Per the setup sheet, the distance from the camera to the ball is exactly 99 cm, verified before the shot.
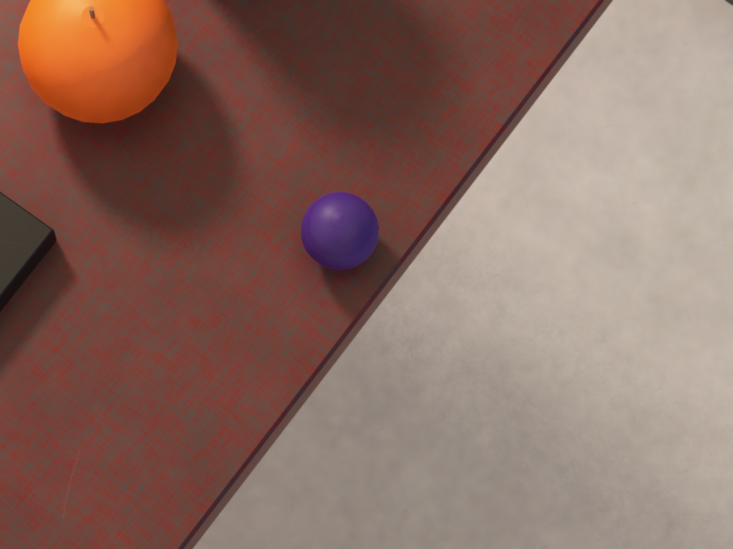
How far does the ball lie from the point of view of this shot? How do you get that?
Depth ≈ 99.0 cm (given)
No estimate is needed, so the answer is 99.0 cm.
